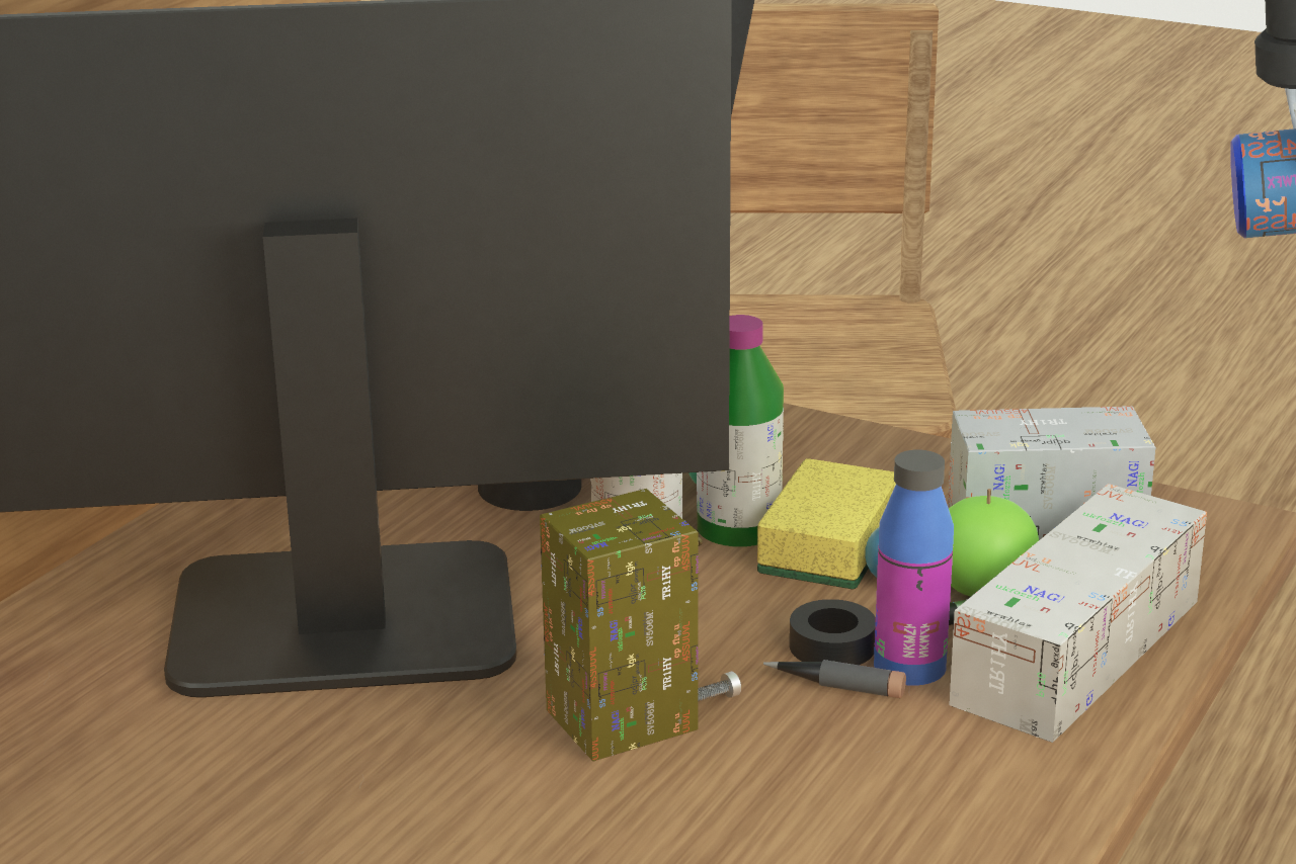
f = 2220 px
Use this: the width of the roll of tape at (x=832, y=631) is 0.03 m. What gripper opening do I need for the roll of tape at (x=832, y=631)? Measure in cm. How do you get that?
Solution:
Actual size ~ 3.0 cm (as stated)
No estimate is needed, so the answer is 3.0 cm.
